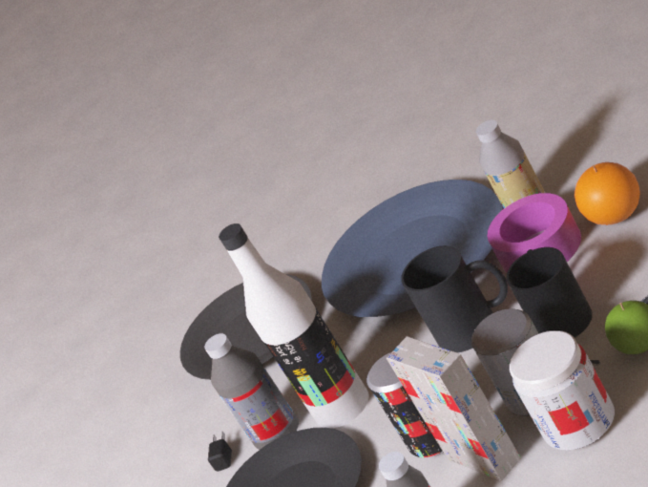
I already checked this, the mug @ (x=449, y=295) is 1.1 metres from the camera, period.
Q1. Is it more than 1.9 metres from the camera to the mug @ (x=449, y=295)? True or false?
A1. False.

